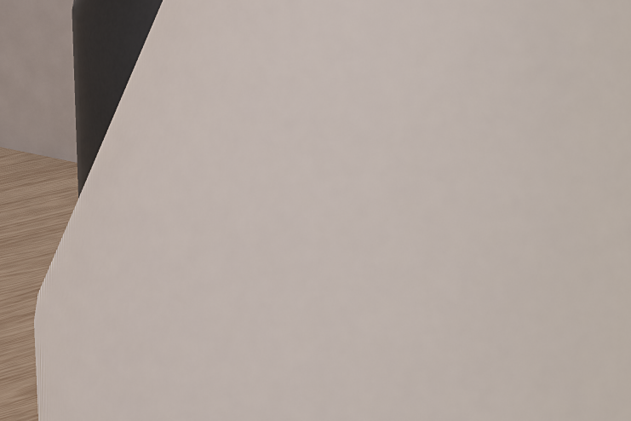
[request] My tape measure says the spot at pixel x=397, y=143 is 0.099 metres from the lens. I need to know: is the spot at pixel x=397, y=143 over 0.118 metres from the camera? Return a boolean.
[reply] false
